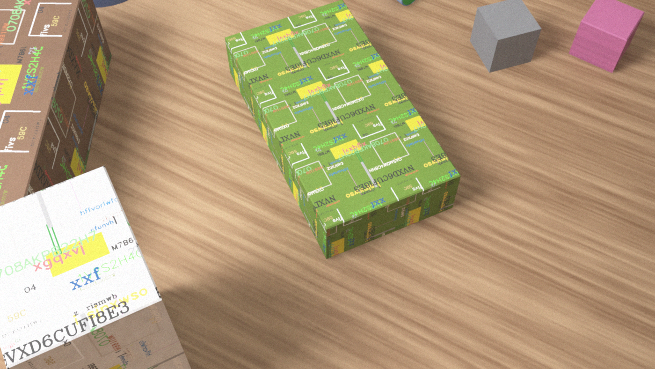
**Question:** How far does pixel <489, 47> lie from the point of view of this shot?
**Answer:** 54.7 cm

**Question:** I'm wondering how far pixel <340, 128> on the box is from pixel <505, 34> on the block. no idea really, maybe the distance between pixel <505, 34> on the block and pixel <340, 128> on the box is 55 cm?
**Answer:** 14.4 cm

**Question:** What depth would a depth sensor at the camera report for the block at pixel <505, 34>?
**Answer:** 53.3 cm

